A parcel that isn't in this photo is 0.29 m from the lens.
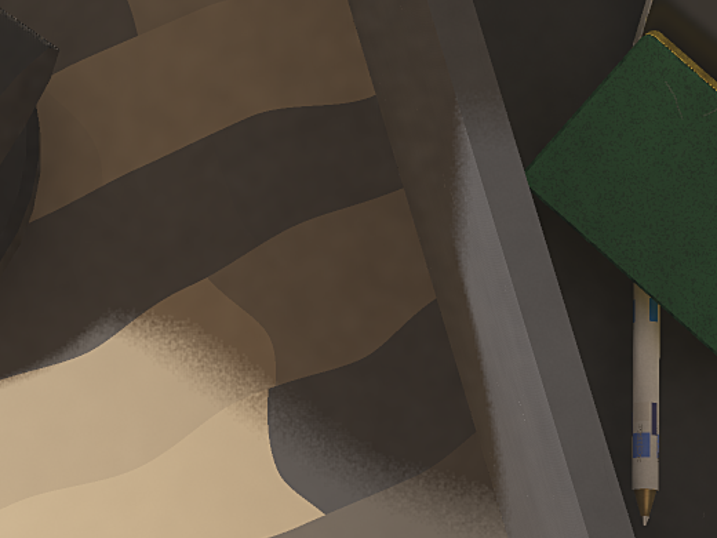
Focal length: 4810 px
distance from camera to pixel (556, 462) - 1.38 m.
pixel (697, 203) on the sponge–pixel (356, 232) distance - 0.12 m.
